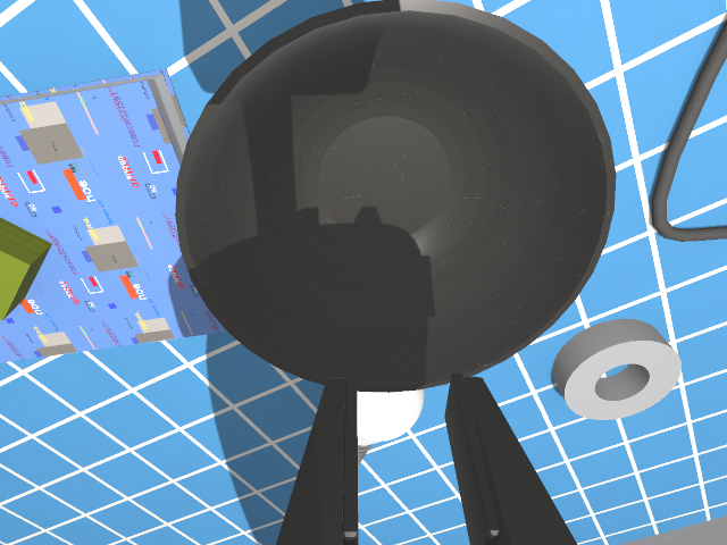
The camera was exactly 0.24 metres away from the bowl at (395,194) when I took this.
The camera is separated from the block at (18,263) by 0.21 metres.
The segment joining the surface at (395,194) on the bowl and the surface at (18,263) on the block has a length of 0.18 metres.
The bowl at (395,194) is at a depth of 0.24 metres.
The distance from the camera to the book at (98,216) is 0.22 metres.
